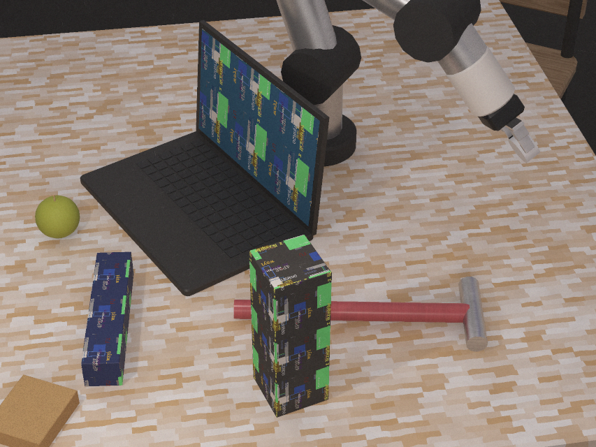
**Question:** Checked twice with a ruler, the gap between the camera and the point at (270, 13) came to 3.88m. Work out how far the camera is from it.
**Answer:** 3.88m.

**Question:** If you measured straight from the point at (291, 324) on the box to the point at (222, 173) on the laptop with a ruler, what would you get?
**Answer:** I get 0.51m.

